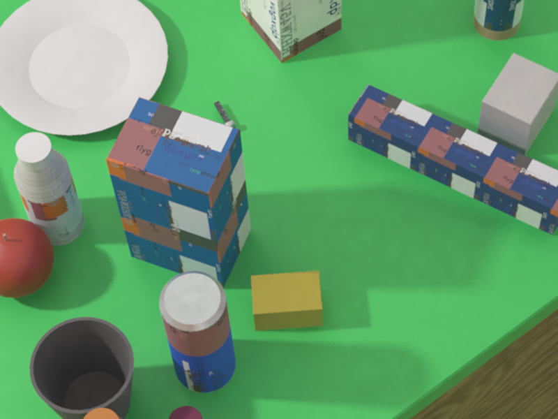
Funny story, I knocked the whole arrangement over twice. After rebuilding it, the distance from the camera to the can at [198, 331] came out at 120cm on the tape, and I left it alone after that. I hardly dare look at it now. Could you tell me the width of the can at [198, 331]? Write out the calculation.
Depth: about 120.0 cm, as given
Edge pixels: (166, 337), (230, 326)
Span in the image = sqrt((230 - 166)^2 + (337 - 326)^2) = 65 px
Focal length: about 1510 px
True span = depth * span in the image / focal length = 120.0 * 65 / 1510 = 5.2 cm
